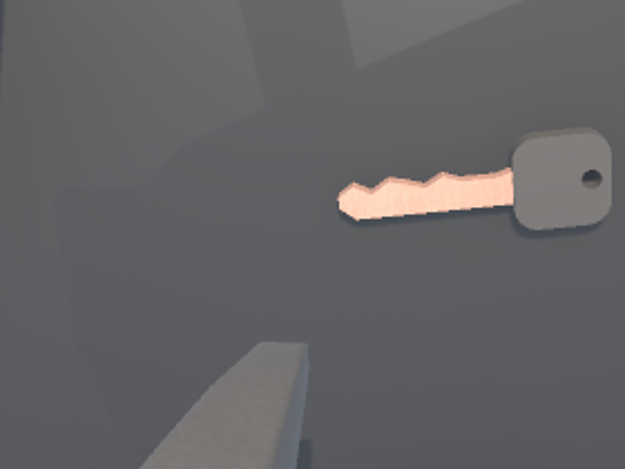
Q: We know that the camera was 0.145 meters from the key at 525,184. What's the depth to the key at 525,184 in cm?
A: 14.5 centimetres
